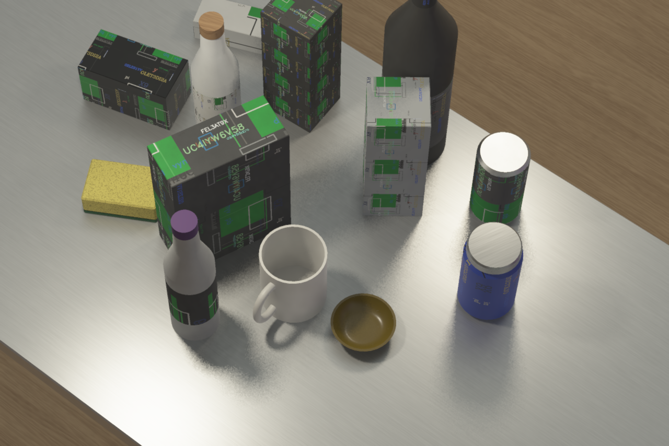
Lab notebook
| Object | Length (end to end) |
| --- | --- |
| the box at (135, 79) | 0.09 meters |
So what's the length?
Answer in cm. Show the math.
True span ≈ 9.0 cm (given)
There's nothing to calculate: the length is 9.0 cm.
